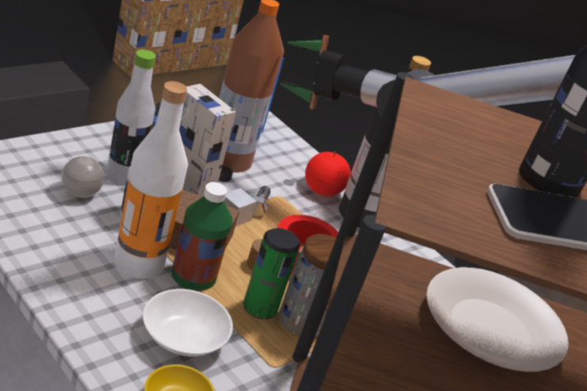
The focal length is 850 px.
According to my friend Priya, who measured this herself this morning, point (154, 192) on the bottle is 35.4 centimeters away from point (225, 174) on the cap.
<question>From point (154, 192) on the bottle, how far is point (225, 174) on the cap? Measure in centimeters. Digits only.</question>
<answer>35.4</answer>
